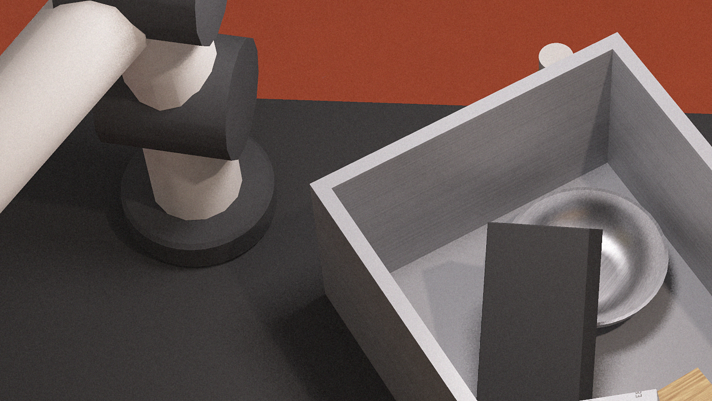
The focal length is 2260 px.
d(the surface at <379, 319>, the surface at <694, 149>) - 29 centimeters
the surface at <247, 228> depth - 201 centimeters
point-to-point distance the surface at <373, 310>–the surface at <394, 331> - 4 centimeters
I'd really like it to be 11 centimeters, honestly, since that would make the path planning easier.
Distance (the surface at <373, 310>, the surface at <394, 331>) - 4 centimeters
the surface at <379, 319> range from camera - 186 centimeters
